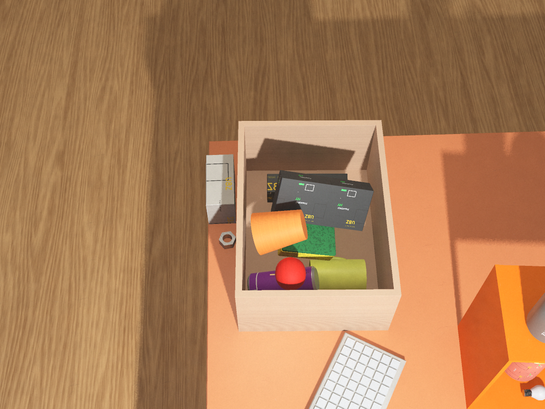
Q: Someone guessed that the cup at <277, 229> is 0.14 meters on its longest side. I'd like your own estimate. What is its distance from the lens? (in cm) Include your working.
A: Physical span ≈ 10.1 cm
Edges: (252, 235), (305, 224)
Apparent span = sqrt((305 - 252)^2 + (235 - 224)^2) = 54 px
Focal length ≈ 700 px
Depth = focal length * physical span / apparent span = 700 * 10.1 / 54 = 130.9 cm
